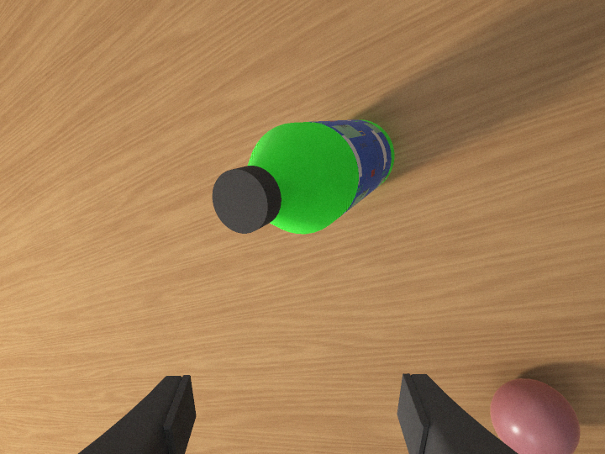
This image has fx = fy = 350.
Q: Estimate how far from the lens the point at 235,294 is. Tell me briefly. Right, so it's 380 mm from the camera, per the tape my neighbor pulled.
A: It's 380 mm away.
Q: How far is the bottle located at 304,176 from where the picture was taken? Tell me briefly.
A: The camera is 154 mm from the bottle located at 304,176.
